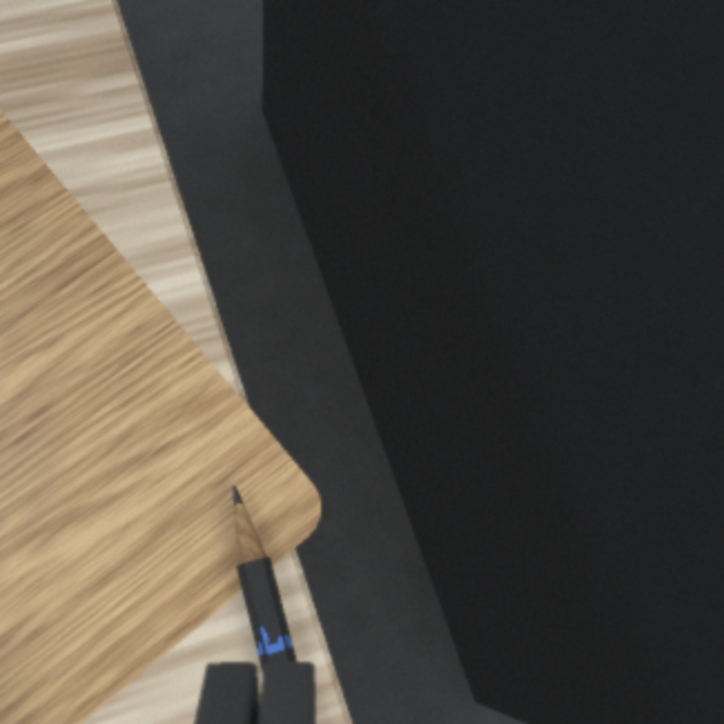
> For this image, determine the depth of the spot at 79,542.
Depth: 18.9 centimeters.
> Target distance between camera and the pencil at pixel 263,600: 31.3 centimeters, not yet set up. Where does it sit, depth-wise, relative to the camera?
18.2 centimeters from the camera.
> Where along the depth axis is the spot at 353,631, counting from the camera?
105 centimeters, roughly.
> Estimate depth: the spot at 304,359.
About 120.4 centimeters from the camera.
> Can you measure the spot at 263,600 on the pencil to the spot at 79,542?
My estimate is 5.7 centimeters.
